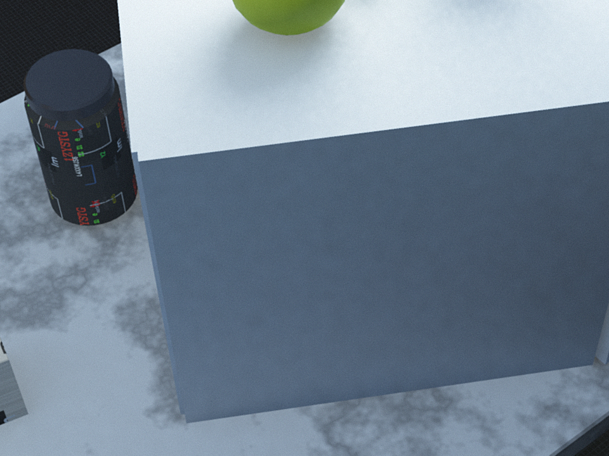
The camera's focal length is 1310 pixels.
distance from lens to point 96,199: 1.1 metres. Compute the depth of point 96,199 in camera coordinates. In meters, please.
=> 1.1 metres
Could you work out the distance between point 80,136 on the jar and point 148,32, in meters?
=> 0.214 metres
